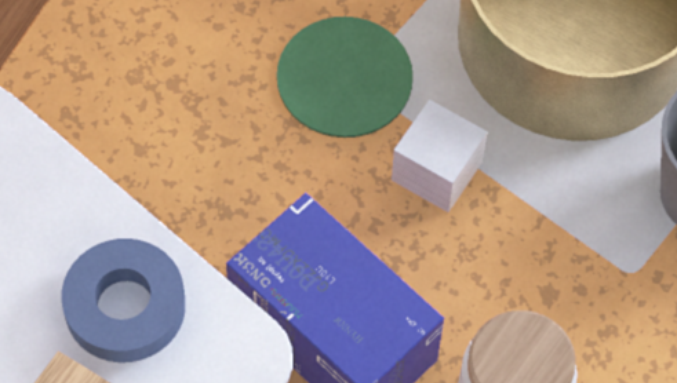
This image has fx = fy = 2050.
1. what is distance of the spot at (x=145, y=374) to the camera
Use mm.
1185 mm
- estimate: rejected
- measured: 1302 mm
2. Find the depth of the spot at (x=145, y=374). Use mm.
1302 mm
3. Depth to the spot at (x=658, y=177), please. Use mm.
1541 mm
